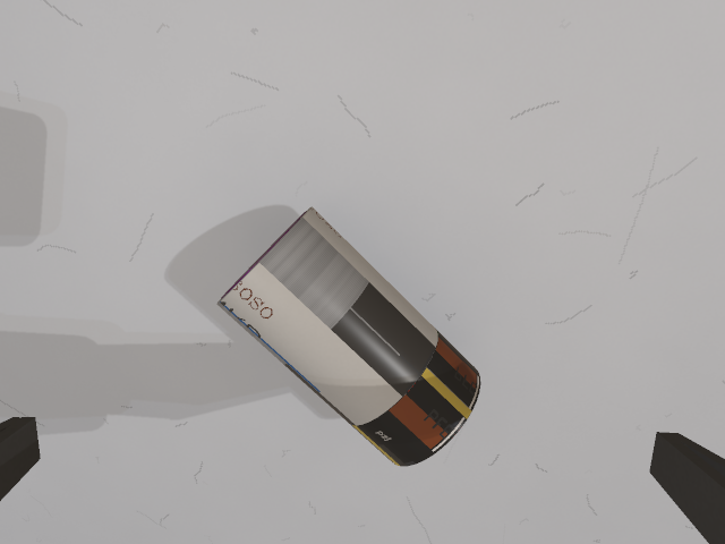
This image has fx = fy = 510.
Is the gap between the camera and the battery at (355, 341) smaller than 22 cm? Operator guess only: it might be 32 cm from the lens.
Yes.
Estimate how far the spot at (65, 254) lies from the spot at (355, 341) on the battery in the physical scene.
It's about 9.5 cm.
